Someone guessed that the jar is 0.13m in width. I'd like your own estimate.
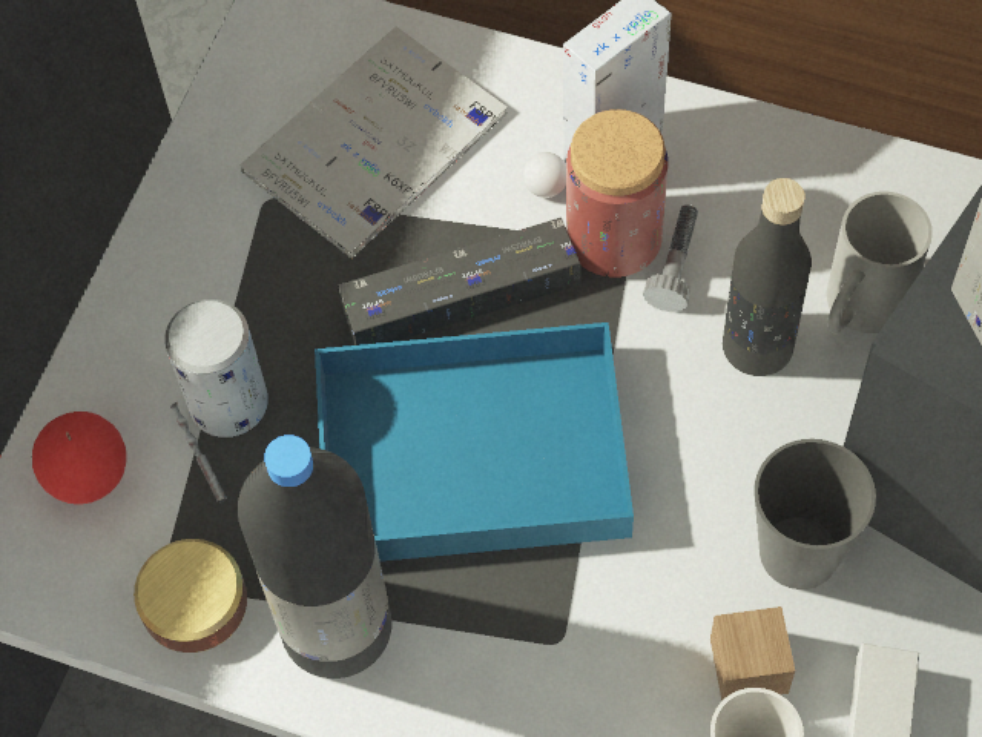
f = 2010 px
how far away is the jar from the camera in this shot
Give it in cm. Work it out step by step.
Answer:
Physical size: about 8.0 cm
Edge pixels: (566, 193), (665, 193)
Size in pixels = 665 - 566 = 99 px
Depth = focal length * physical size / size in pixels = 2010 * 8.0 / 99 = 162.4 cm
